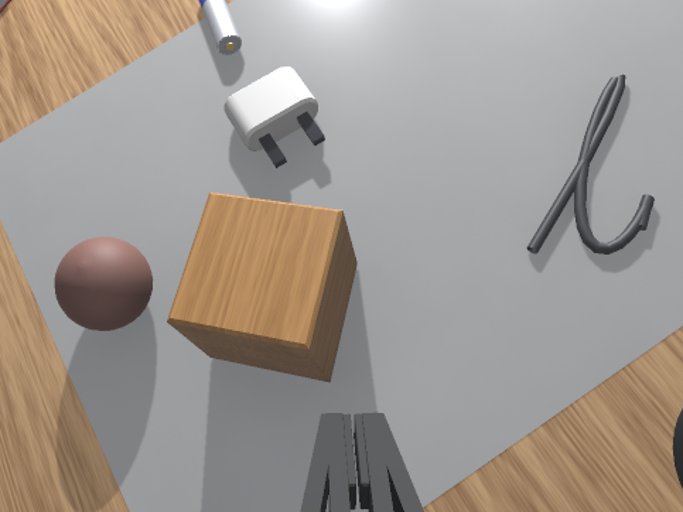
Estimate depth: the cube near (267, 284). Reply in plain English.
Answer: The cube near (267, 284) is at a depth of 24 cm.
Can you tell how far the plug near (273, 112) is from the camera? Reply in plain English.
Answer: The depth of the plug near (273, 112) is 31.6 cm.
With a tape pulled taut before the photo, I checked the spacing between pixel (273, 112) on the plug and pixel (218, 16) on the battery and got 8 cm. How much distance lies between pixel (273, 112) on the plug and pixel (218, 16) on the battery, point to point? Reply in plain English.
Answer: In the real scene, pixel (273, 112) on the plug and pixel (218, 16) on the battery are separated by 8 cm, point to point.
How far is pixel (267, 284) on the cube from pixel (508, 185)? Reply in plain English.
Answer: The Euclidean distance from pixel (267, 284) on the cube to pixel (508, 185) measures 13.1 cm.
